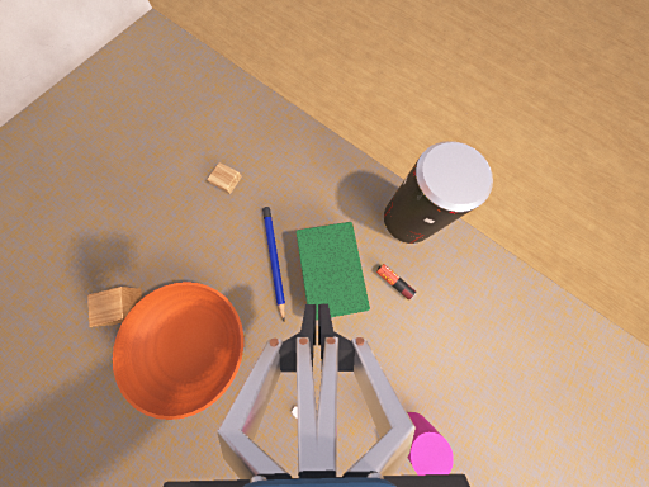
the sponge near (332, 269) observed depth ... 11 in
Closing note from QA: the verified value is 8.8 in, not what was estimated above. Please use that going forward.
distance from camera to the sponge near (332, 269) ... 8.8 in
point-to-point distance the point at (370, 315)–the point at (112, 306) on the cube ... 8.8 in
